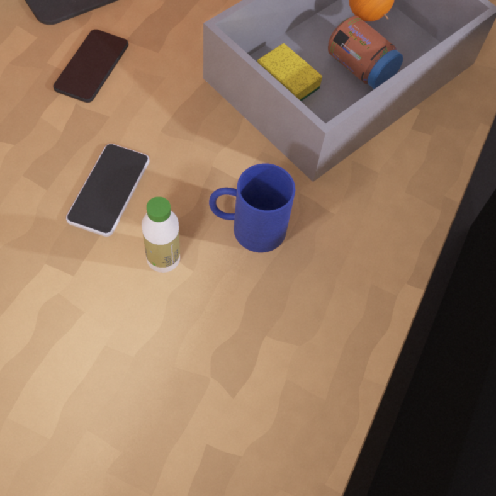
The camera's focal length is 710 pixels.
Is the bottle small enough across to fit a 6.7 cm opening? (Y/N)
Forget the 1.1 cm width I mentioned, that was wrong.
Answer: Y.
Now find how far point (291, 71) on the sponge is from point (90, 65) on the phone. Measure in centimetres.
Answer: 32.4 cm.
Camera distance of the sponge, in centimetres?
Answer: 113.3 cm.
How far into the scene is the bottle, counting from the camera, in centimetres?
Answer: 90.3 cm.
